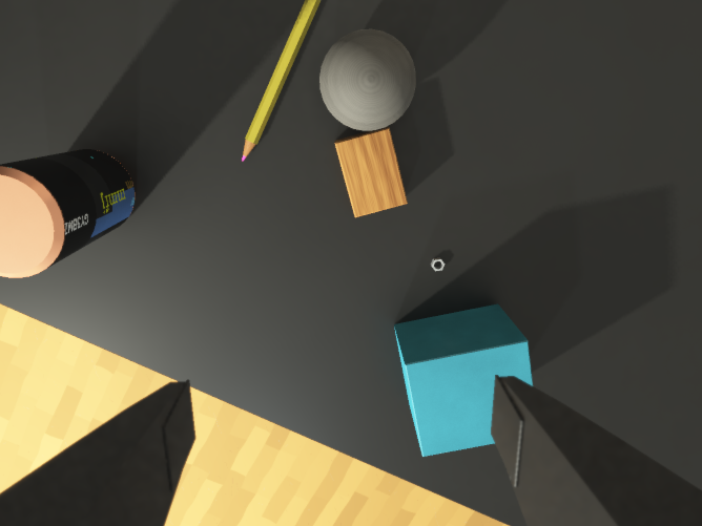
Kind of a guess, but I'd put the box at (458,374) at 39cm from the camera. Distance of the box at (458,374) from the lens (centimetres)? 38.9 cm.
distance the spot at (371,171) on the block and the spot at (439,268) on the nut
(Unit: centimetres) 10.3 cm.
